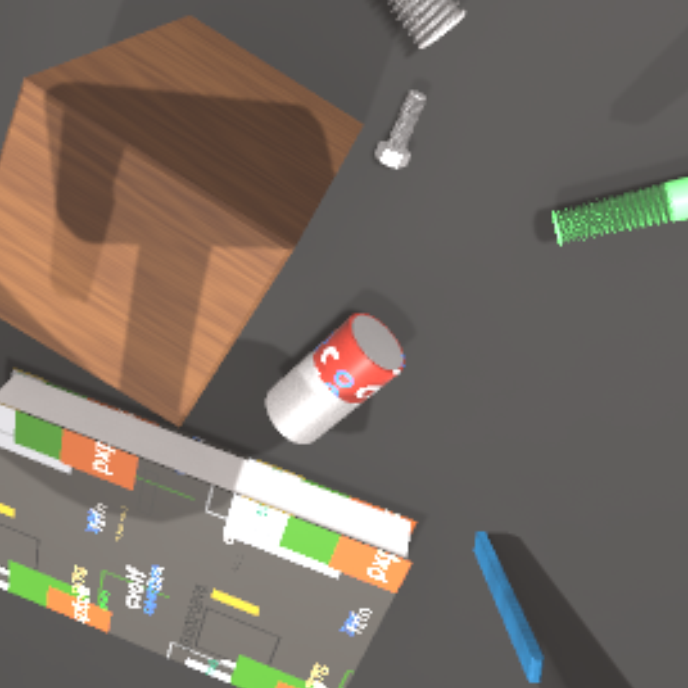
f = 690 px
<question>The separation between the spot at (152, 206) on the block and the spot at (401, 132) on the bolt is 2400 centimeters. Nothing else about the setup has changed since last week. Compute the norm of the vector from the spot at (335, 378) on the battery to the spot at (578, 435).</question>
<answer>9.5 centimeters</answer>
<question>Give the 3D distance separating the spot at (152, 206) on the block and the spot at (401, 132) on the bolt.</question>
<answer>2400 centimeters can't be right. It looks like about 9.7 centimeters.</answer>
